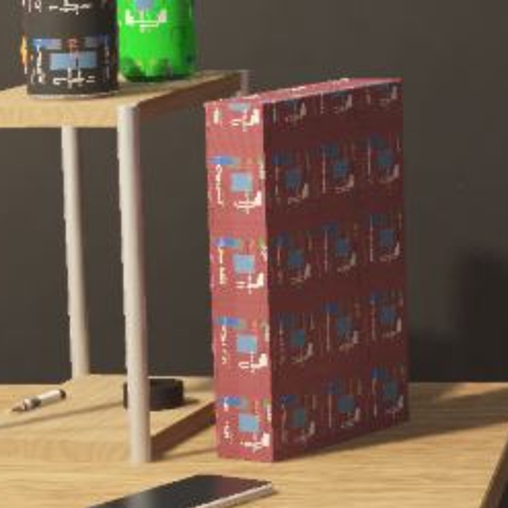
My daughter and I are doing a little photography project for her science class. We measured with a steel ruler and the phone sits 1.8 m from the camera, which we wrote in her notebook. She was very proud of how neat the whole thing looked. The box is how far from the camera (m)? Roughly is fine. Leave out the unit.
1.9

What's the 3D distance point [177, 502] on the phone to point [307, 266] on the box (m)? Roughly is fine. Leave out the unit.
0.2

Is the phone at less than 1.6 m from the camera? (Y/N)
N.

